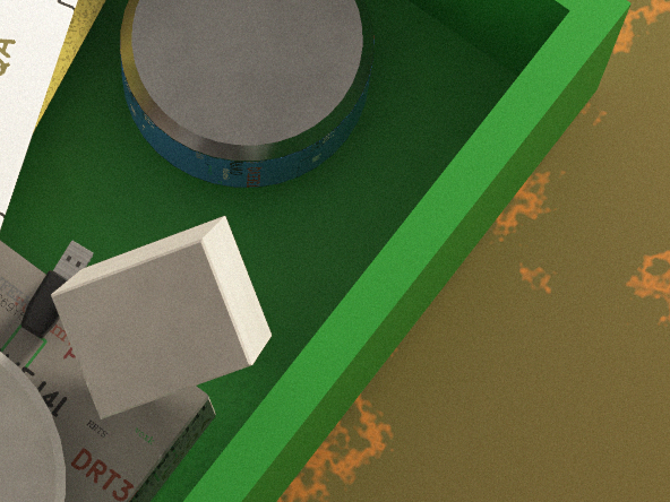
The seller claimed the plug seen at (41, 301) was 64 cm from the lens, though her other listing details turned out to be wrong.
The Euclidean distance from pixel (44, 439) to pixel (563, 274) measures 19.6 cm.
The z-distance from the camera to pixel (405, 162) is 89 cm.
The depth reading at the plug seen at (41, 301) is 80.7 cm.
